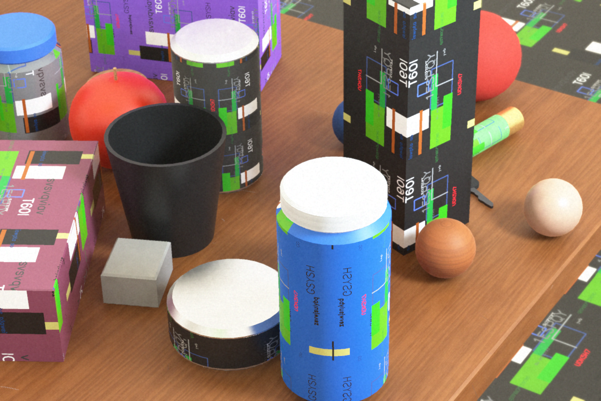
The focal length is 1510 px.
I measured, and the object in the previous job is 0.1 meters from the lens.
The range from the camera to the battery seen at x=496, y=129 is 1.208 meters.
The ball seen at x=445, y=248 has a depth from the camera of 1.047 meters.
